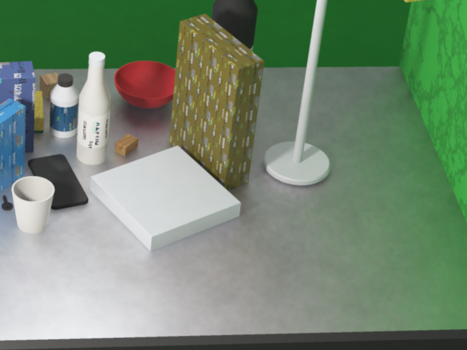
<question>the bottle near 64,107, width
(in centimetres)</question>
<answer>5 centimeters</answer>
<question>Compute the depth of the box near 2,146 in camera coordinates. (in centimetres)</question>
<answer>280 centimeters</answer>
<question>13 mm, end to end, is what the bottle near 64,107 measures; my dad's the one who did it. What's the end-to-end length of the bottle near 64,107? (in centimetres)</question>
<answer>That 13 mm doesn't fit this picture. I'd estimate 13 centimeters.</answer>
